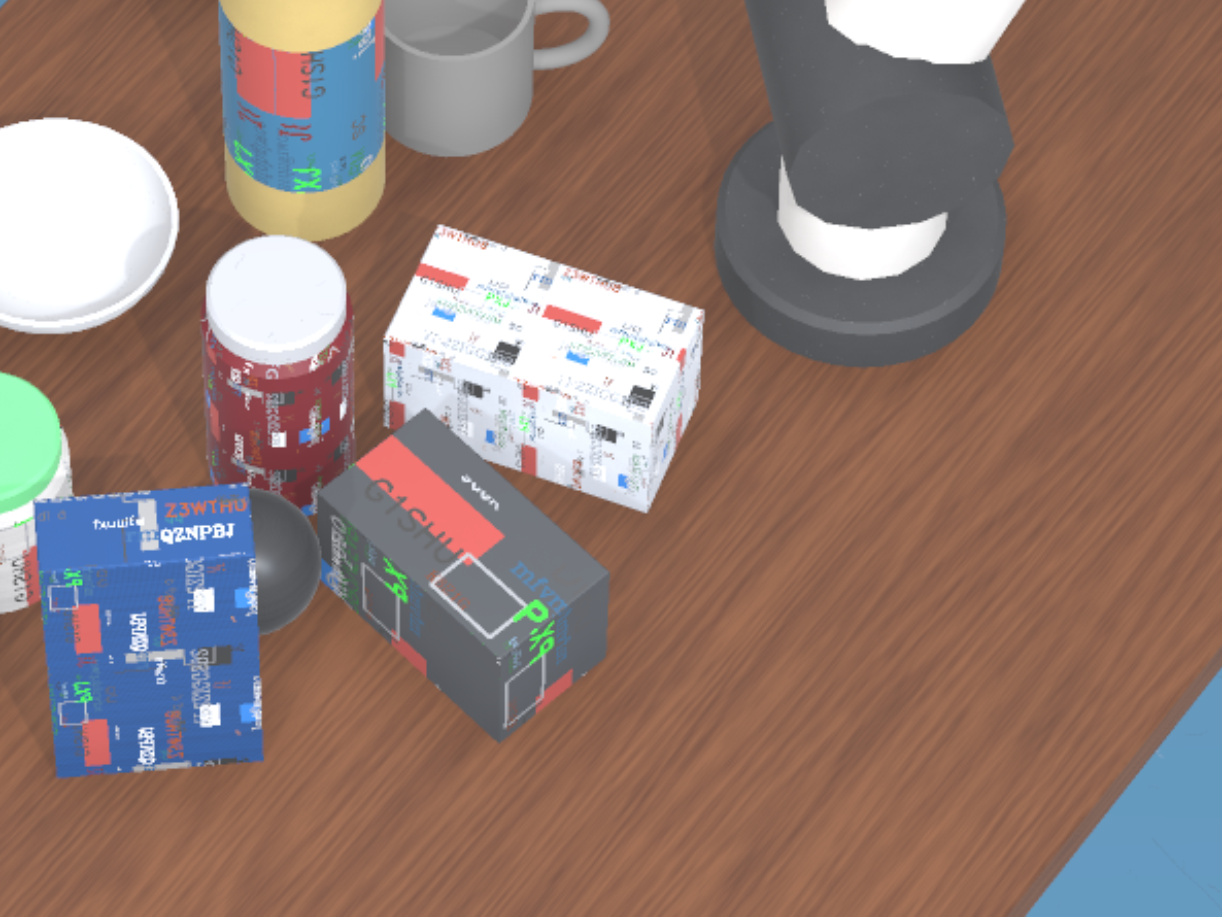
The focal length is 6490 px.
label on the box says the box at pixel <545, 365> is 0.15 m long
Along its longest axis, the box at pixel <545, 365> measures 0.15 m.
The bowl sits 3.18 m from the camera.
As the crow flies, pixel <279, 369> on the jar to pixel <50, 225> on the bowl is 0.24 m.
